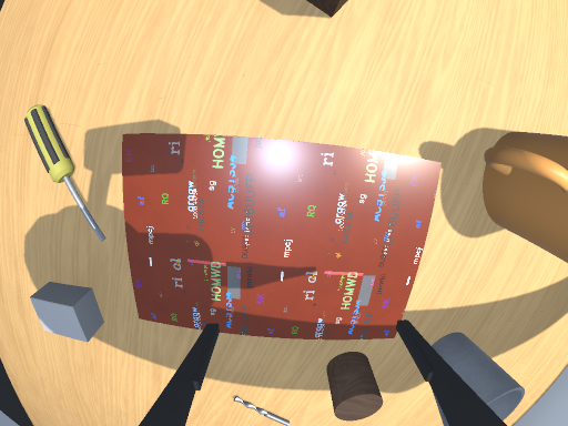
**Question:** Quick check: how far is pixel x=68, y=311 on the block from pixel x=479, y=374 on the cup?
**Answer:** 12.6 inches.

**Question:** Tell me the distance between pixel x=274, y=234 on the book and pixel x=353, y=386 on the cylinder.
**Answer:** 5.1 inches.

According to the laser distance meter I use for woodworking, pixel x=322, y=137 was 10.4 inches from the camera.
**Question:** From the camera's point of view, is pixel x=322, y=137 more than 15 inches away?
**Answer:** No.

